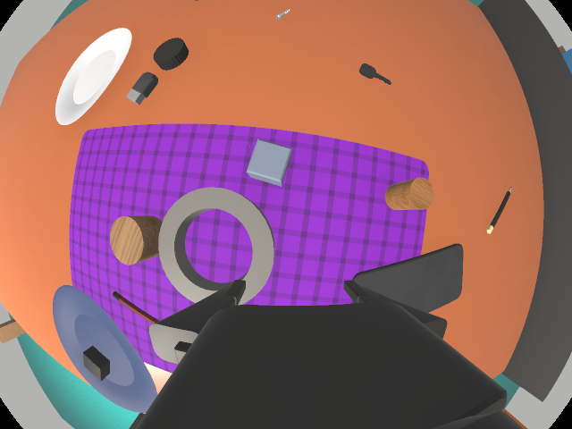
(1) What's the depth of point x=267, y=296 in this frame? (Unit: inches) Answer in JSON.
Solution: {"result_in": 8}
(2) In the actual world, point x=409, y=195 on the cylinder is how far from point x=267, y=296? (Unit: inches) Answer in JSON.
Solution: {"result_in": 6.5}
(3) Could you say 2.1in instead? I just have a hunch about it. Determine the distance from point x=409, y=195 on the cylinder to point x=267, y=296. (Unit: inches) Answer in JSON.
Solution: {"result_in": 6.5}
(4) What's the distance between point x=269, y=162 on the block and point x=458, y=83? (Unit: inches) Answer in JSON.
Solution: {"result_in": 13.2}
